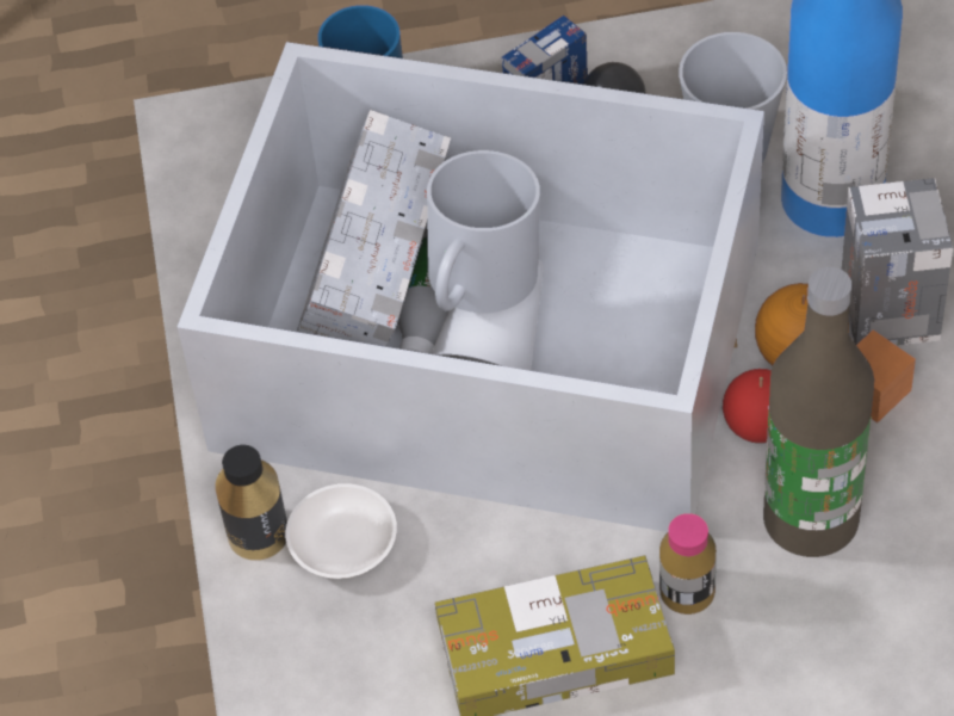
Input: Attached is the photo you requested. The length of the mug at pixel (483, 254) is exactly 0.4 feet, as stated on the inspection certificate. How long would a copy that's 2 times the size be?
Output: That comes to 0.8 feet.
